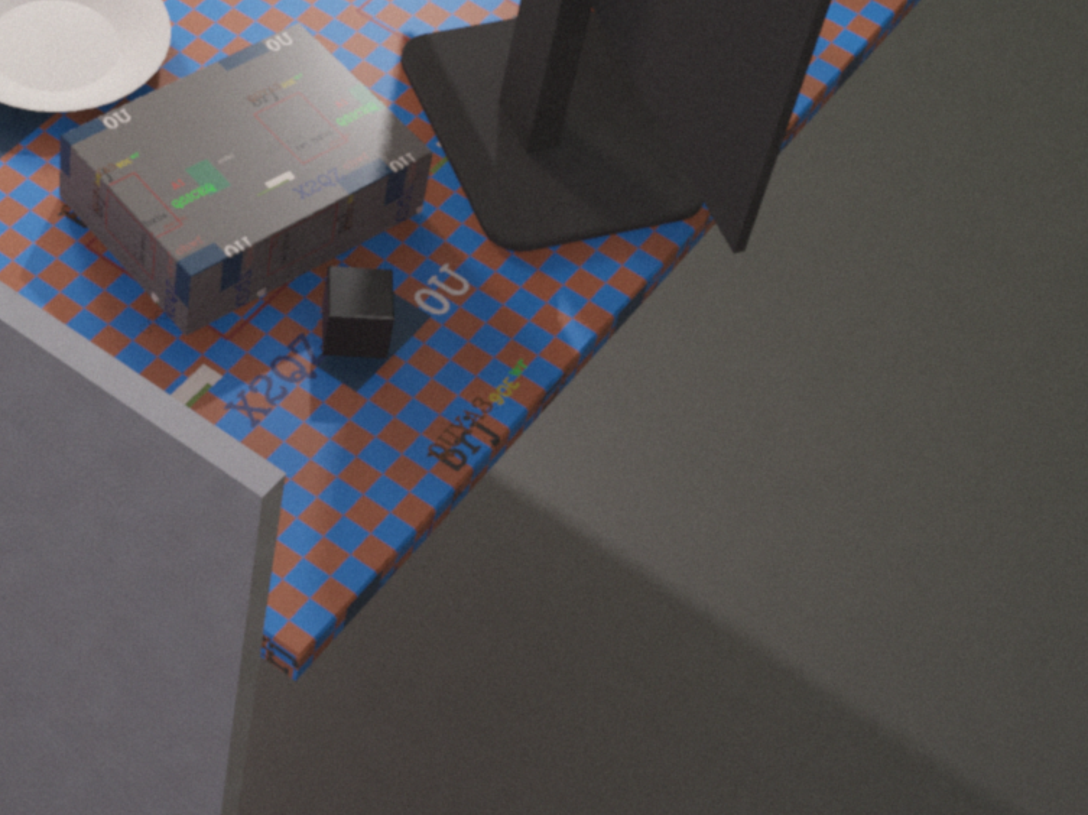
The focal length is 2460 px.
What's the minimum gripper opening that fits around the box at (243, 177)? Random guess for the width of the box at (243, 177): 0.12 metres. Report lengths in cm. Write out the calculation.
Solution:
Distance ≈ 171.2 cm
Endpoints: (105, 245), (379, 100)
Size in pixels = √((379 - 105)² + (245 - 100)²) = 310 px
Physical size = distance · size in pixels / focal length = 171.2 · 310 / 2460 = 21.6 cm
